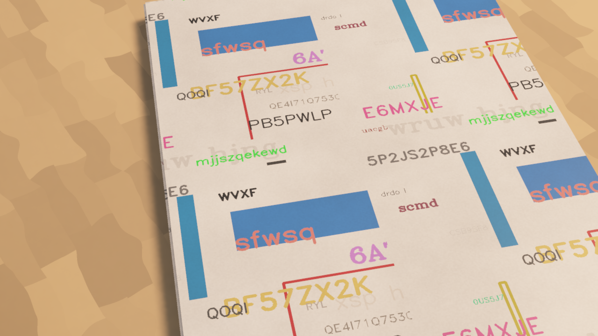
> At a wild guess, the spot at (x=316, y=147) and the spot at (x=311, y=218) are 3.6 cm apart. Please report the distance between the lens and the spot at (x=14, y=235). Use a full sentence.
The range from the camera to the spot at (x=14, y=235) is 33.5 cm.
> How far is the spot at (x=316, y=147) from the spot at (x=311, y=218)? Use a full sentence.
Measured point to point, the spot at (x=316, y=147) and the spot at (x=311, y=218) are 3.7 cm apart.
